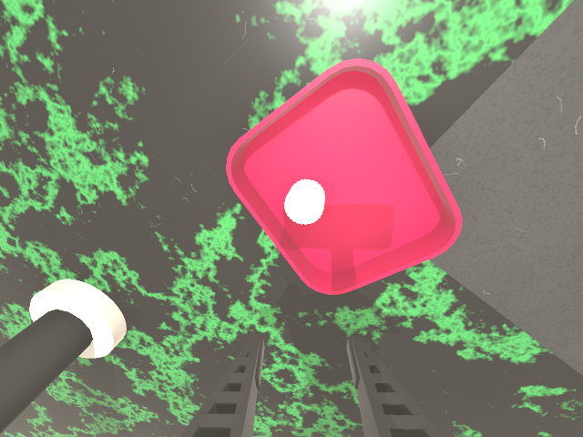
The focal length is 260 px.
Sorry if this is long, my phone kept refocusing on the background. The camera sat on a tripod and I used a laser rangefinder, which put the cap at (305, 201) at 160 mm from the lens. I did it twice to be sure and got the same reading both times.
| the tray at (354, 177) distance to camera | 167 mm |
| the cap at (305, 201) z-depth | 160 mm |
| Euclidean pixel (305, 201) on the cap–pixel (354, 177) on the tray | 37 mm |
